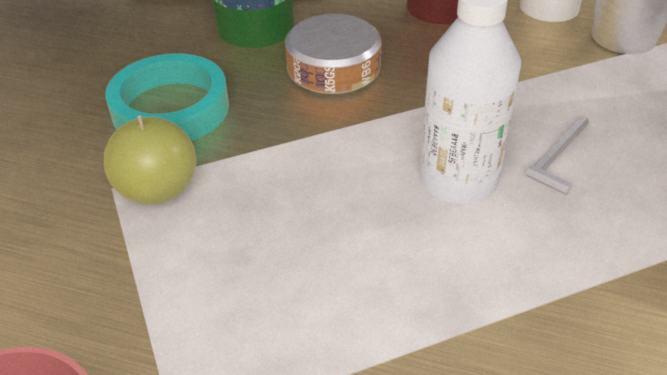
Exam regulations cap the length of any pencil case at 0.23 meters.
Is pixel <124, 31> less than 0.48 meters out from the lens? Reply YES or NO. NO
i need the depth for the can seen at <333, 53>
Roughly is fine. 0.62 meters
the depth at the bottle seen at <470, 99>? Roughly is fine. 0.47 meters
